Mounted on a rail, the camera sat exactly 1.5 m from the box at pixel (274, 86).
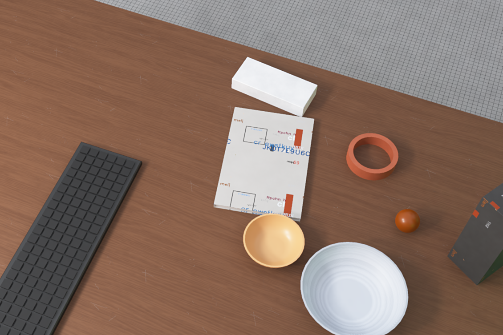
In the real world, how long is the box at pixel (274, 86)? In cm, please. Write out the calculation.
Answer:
Depth ≈ 150.0 cm (as stated)
Edge pixels: (237, 71), (310, 101)
Size in pixels = √((310 − 237)² + (101 − 71)²) = 79 px
Focal length ≈ 730 px
Actual size = depth × size in pixels ÷ focal length = 150.0 × 79 ÷ 730 = 16.2 cm
